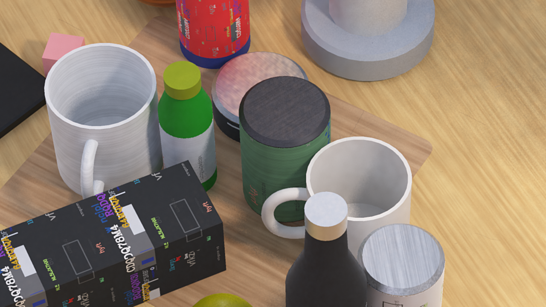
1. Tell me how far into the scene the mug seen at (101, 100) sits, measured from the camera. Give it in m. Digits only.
1.68
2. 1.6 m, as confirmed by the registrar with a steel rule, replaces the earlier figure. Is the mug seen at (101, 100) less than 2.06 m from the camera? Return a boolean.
true
